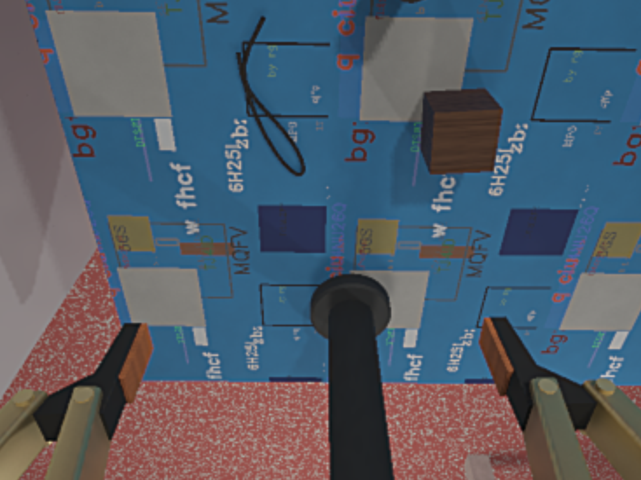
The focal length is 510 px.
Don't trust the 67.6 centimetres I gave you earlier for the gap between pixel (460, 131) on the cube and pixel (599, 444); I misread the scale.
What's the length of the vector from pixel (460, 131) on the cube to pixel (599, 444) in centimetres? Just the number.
30.8
